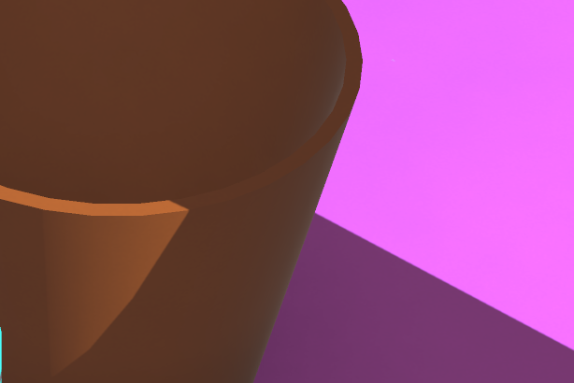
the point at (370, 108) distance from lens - 55.1 cm
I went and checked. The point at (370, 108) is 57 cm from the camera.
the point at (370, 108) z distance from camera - 57 cm
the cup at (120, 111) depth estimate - 50.6 cm
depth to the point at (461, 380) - 50.6 cm
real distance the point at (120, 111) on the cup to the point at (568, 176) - 11.3 cm
